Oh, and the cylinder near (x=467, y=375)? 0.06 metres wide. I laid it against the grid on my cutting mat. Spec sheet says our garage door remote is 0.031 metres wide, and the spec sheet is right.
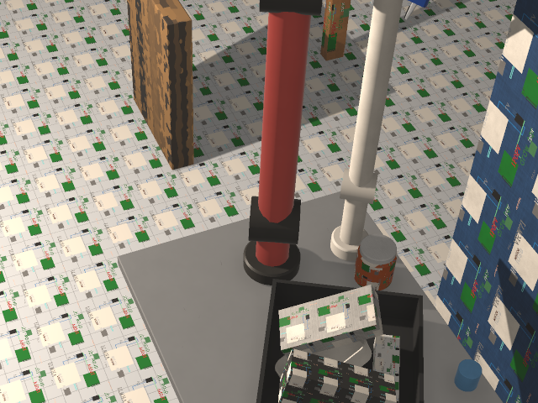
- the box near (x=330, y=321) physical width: 0.13 metres.
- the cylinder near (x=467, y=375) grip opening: 0.06 metres.
